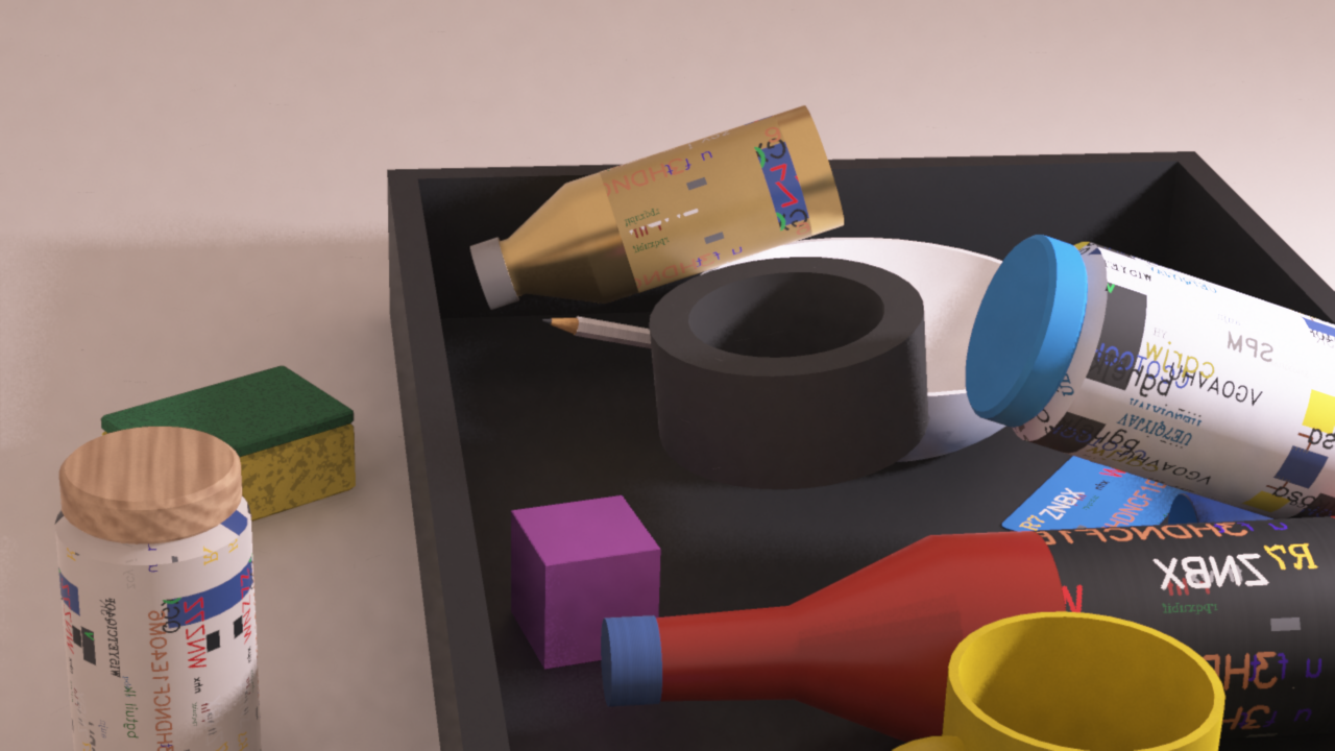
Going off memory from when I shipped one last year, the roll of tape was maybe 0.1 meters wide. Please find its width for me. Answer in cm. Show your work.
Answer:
Depth ≈ 94.4 cm
Edge pixels: (655, 384), (925, 362)
Size in the image = √((925 - 655)² + (384 - 362)²) = 271 px
Focal length ≈ 2480 px
True size = depth · size in the image / focal length = 94.4 · 271 / 2480 = 10.3 cm
